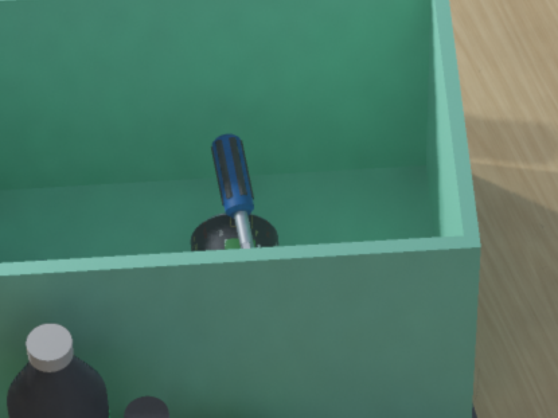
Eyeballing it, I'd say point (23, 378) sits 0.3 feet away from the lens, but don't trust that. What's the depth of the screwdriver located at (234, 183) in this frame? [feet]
7.1 feet.
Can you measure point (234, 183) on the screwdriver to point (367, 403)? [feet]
0.6 feet.
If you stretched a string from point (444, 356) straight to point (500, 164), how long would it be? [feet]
0.9 feet.
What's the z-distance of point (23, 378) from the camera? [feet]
6.5 feet.
